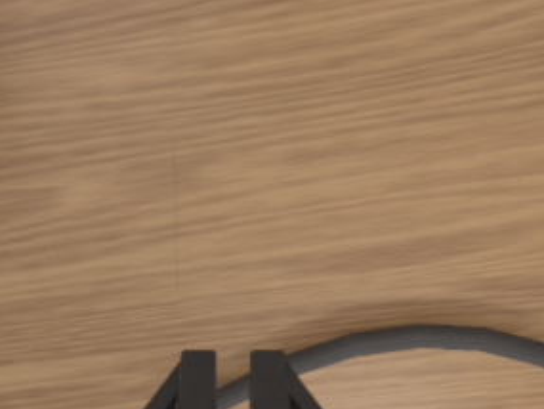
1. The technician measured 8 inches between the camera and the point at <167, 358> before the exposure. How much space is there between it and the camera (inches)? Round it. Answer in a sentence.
The answer is 8 inches.
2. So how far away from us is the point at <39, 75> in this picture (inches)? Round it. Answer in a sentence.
That's 7 inches.
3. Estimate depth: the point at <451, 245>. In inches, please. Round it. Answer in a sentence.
It's 8 inches away.
